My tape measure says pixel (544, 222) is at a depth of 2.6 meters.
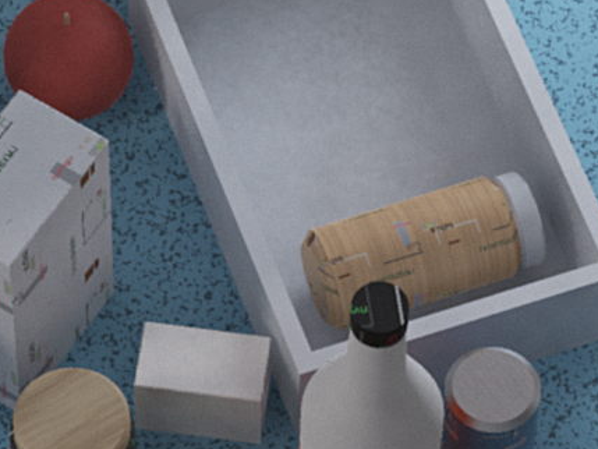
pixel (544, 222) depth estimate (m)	2.6
